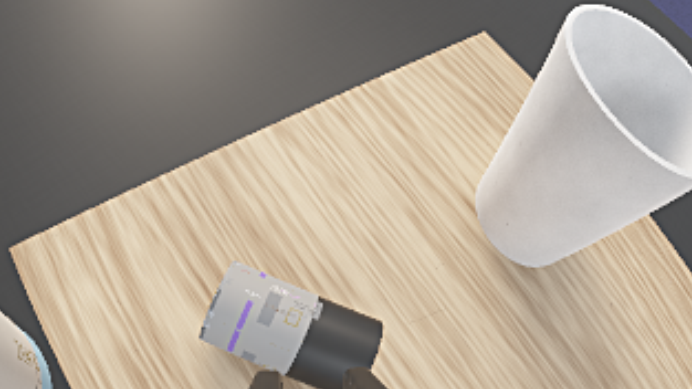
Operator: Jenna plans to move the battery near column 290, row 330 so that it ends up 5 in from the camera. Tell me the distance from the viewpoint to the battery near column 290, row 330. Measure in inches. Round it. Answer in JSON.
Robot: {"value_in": 7}
